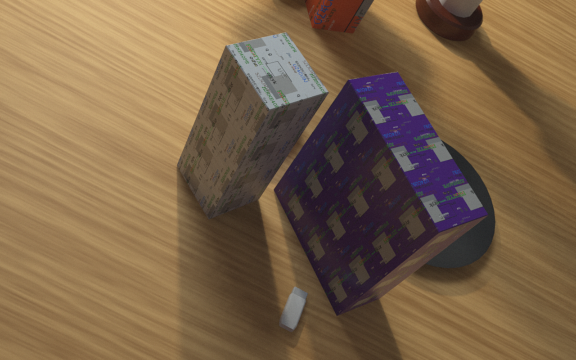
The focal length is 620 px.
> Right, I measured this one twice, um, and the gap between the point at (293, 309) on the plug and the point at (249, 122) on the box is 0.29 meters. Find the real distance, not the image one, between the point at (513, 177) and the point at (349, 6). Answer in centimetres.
46.3
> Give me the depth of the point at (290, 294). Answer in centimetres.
89.5
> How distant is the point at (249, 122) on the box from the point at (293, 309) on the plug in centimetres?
29
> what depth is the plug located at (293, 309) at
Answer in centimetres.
87.7
